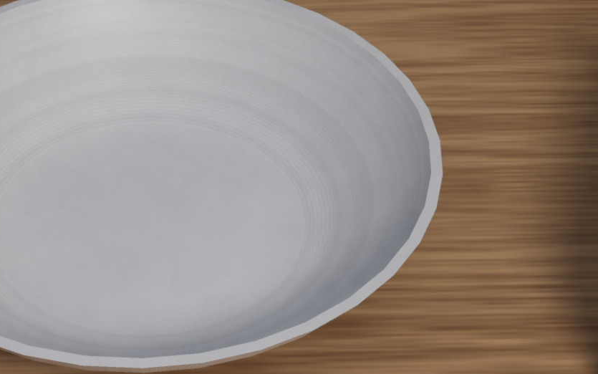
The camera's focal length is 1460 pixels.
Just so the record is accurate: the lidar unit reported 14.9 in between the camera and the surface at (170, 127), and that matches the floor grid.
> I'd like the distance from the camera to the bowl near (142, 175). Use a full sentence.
The bowl near (142, 175) sits 14.3 in from the camera.
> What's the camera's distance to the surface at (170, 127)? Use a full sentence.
The surface at (170, 127) is at a depth of 14.9 in.
